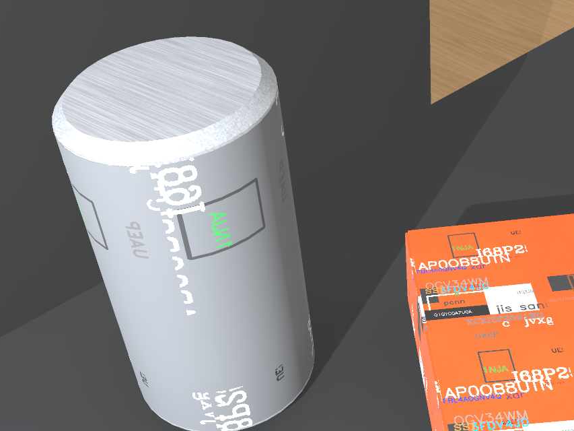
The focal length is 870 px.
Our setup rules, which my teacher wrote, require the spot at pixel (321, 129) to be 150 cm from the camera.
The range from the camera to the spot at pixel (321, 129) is 89 cm.
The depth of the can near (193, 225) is 24 cm.
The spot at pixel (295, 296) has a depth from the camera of 29 cm.
